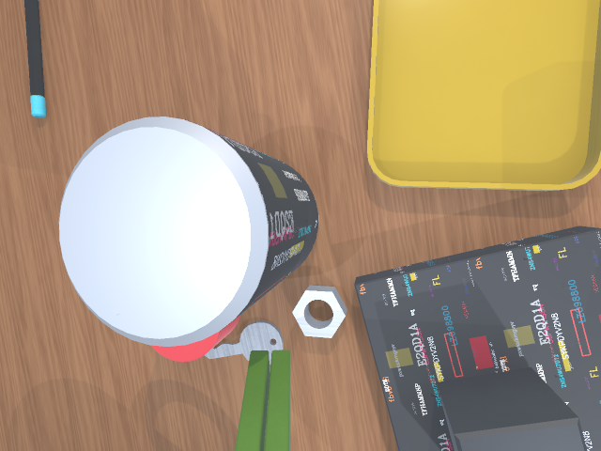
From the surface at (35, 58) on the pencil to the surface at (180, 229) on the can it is 21 centimetres.
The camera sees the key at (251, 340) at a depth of 23 centimetres.
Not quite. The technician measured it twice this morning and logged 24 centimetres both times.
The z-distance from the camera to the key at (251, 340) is 24 centimetres.
